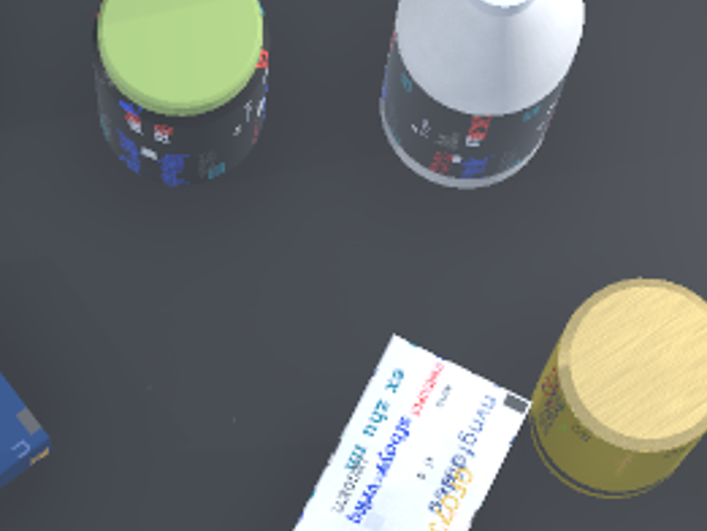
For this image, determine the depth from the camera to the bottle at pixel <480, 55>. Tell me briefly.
It's about 1.29 metres away.
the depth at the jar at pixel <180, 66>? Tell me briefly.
Looks like 1.32 metres.
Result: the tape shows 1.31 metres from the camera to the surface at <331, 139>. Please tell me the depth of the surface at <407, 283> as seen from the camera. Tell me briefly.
1.3 metres.
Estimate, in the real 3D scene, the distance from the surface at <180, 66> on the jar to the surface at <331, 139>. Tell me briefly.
It comes to 0.12 metres.
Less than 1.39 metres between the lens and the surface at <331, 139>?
Yes
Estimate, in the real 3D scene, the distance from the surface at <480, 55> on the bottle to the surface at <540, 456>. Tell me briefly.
It comes to 0.18 metres.
